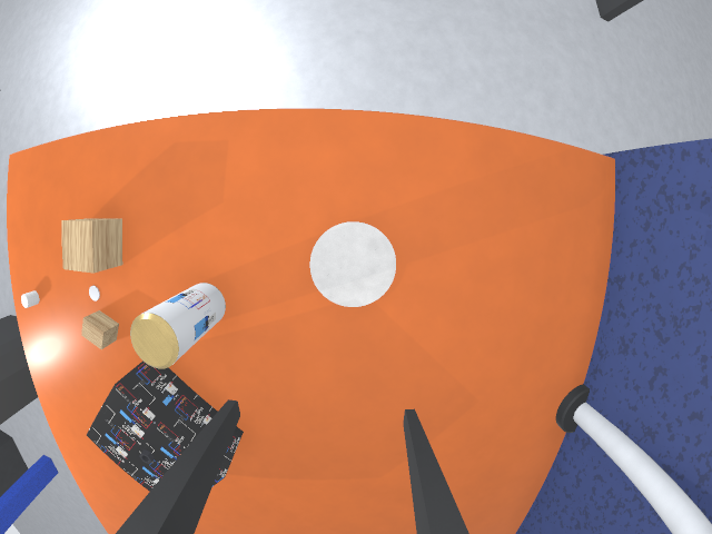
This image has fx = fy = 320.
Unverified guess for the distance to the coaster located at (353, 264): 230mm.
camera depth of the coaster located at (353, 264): 362mm.
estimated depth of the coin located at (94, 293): 353mm.
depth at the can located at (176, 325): 245mm.
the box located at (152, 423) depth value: 286mm.
